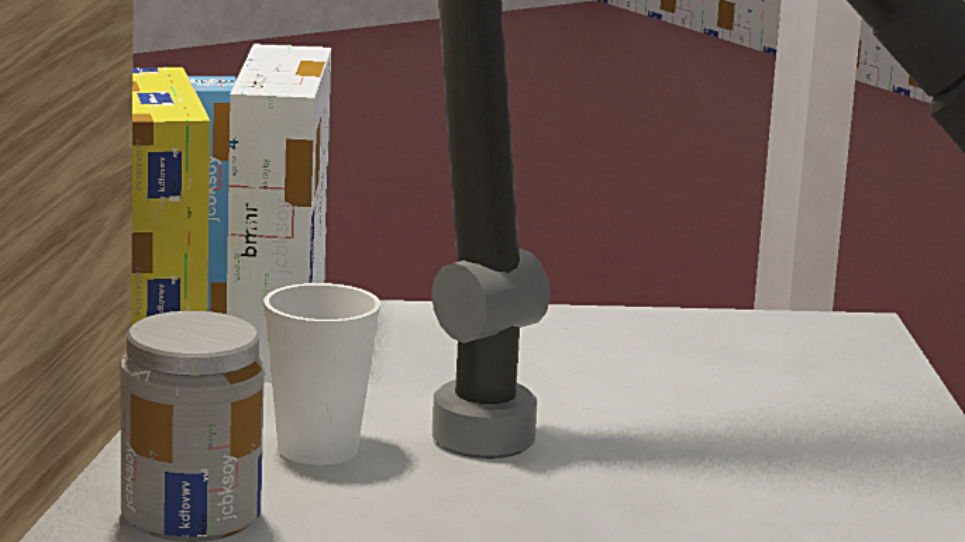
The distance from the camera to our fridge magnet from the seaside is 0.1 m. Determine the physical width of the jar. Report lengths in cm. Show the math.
Distance from the camera ~ 154.4 cm
Opposite edges: (122, 425), (263, 427)
Apparent size = sqrt((263 - 122)**2 + (427 - 425)**2) = 141 px
Focal length ~ 2520 px
Real size = distance from the camera * apparent size / focal length = 154.4 * 141 / 2520 = 8.6 cm
